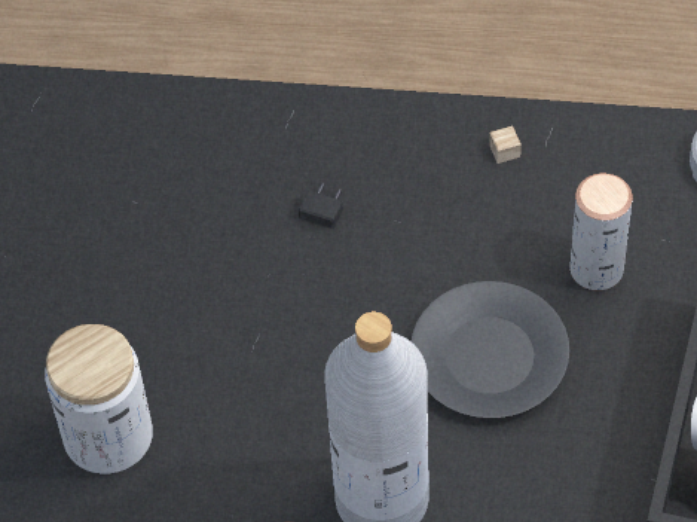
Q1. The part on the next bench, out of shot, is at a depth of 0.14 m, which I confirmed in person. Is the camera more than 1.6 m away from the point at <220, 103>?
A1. yes

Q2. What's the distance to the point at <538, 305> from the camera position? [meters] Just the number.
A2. 2.3

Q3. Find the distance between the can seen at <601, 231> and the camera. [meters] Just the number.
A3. 2.3

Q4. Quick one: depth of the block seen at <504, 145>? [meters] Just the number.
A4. 2.4

